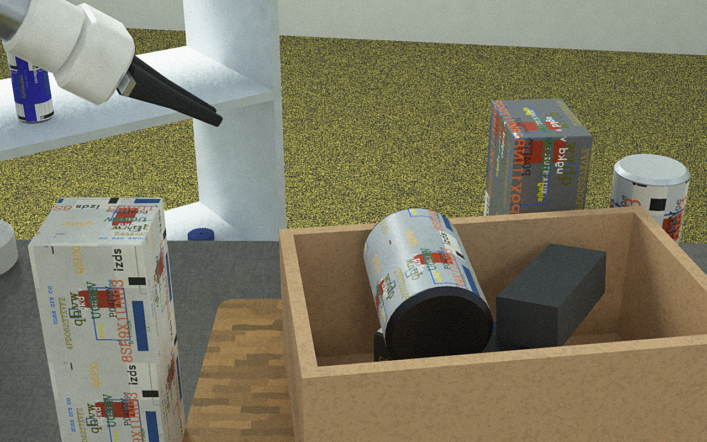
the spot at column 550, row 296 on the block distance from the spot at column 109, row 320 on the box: 0.3m
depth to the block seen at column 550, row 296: 0.675m
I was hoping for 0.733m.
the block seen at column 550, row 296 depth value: 0.675m
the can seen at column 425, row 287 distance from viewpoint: 0.631m
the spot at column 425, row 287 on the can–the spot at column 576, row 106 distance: 2.887m
